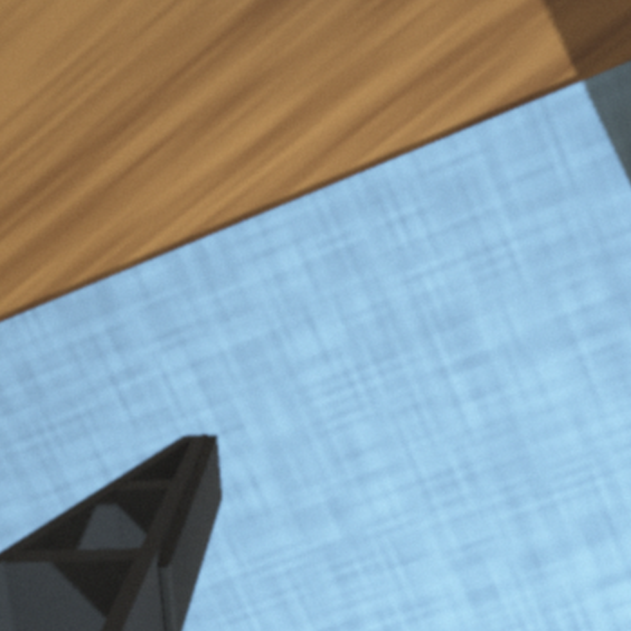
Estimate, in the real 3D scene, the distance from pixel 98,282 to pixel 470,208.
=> about 11.1 cm
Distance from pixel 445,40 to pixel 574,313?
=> about 8.5 cm
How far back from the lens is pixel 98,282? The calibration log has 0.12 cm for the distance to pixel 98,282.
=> That 0.12 cm doesn't fit this picture. I'd estimate 22.5 cm.
